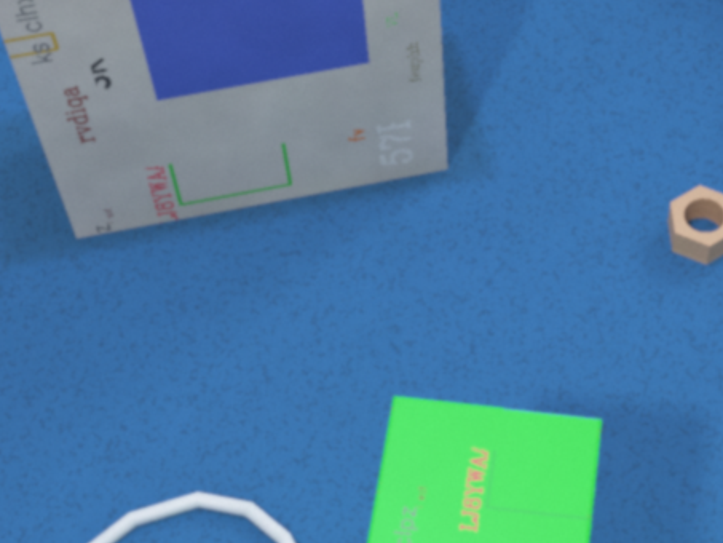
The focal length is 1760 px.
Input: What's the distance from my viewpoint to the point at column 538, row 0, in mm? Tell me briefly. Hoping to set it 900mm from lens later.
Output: Depth: 781mm.
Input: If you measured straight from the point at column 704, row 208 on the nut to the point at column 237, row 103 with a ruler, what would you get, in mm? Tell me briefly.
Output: About 192mm.
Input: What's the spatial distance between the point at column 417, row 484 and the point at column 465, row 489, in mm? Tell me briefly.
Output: Straight line: 13mm.
